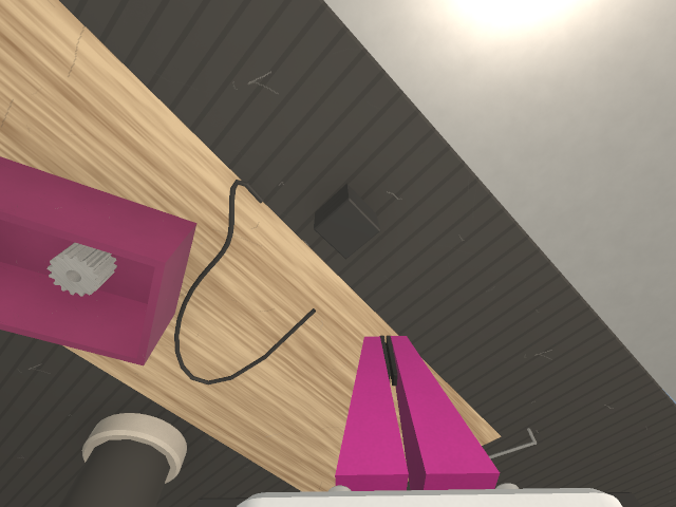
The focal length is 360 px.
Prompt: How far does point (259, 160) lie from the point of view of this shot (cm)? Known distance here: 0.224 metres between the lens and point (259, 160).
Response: 22.4

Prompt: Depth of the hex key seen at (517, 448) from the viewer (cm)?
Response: 36.3

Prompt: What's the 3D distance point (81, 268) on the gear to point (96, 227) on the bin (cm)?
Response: 4.9

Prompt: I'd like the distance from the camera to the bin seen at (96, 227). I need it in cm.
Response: 19.9

